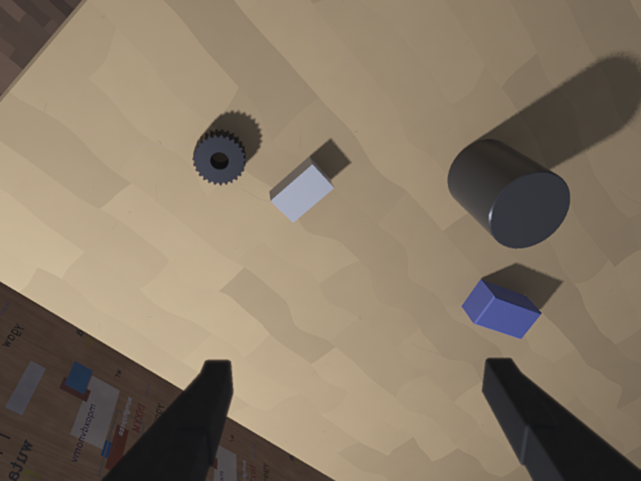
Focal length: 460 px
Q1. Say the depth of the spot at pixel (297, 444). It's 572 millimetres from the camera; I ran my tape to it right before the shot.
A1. It's 572 millimetres away.

